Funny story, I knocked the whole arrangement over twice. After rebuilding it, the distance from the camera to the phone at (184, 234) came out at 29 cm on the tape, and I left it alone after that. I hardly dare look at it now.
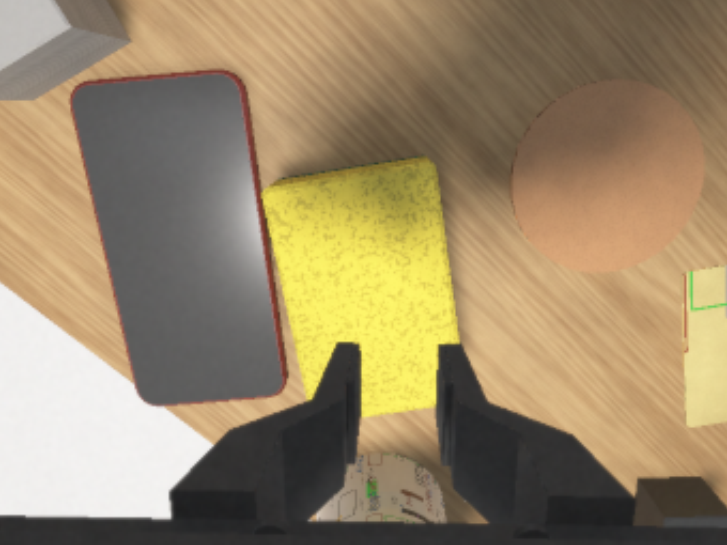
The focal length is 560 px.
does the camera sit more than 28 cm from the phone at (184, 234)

Yes

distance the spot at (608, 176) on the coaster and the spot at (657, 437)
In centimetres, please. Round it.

Approximately 16 cm

